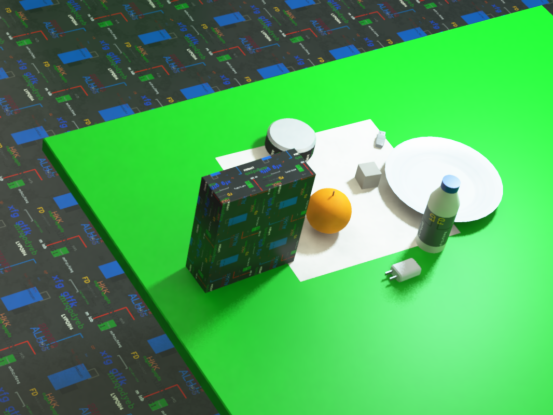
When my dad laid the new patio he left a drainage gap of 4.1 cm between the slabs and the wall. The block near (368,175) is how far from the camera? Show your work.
True size ≈ 4.5 cm
Endpoints: (355, 177), (380, 173)
Size in the image = sqrt((380 - 355)^2 + (177 - 173)^2) = 25 px
Focal length ≈ 1420 px
Depth = focal length * true size / size in the image = 1420 * 4.5 / 25 = 255.6 cm
